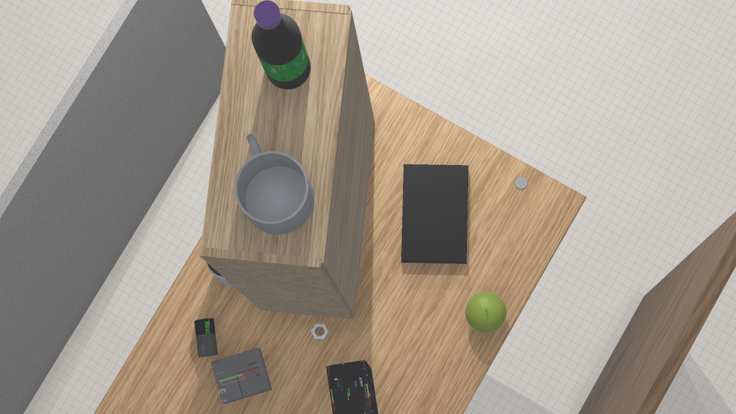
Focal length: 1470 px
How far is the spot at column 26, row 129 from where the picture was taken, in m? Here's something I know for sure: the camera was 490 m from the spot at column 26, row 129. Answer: I think there's been a mix-up: it looks like 3.26 m, not 490 m.
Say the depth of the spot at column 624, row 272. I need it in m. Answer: About 3.14 m.
